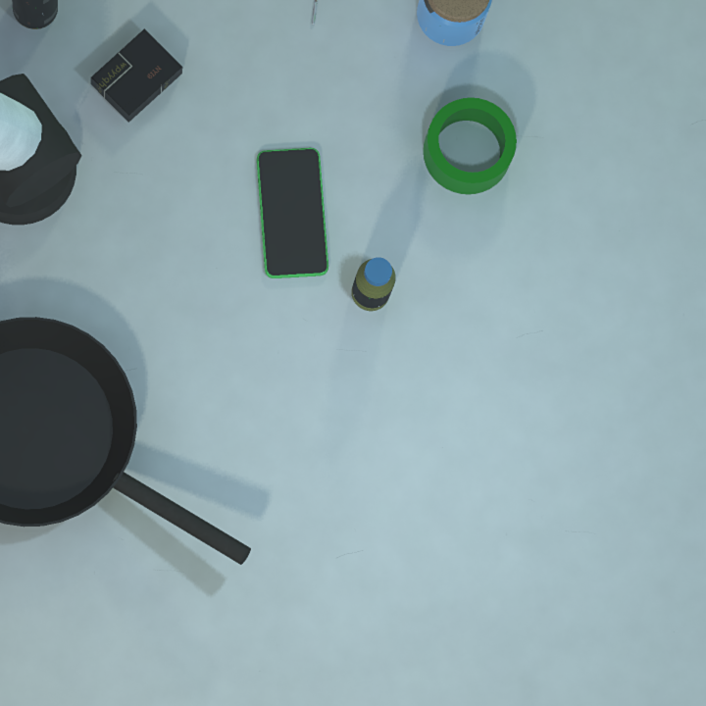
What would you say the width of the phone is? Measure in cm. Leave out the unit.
7

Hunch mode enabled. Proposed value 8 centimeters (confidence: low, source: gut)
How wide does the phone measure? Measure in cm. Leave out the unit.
7

